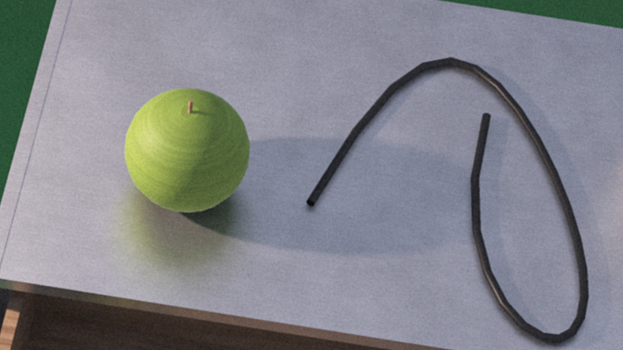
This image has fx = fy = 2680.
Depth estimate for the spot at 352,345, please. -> roughly 1.64 meters
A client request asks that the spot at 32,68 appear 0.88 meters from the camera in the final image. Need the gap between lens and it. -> roughly 3.29 meters
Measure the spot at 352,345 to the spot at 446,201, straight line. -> roughly 0.11 meters
